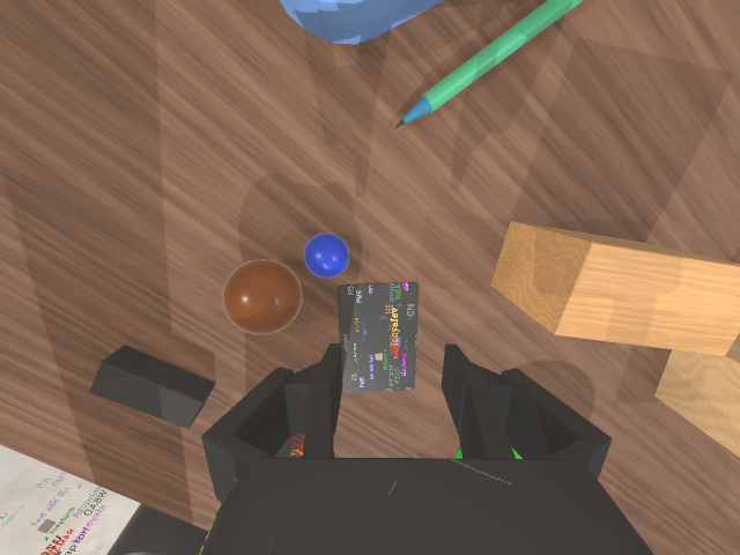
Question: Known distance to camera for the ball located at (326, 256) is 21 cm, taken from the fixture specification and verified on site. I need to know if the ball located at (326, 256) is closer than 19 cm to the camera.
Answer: no

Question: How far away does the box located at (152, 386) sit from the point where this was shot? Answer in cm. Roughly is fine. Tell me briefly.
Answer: 25 cm.

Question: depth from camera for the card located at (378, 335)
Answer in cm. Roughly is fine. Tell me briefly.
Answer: 27 cm.

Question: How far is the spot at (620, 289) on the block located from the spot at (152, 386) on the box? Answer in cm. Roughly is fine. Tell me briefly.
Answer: I get 36 cm.

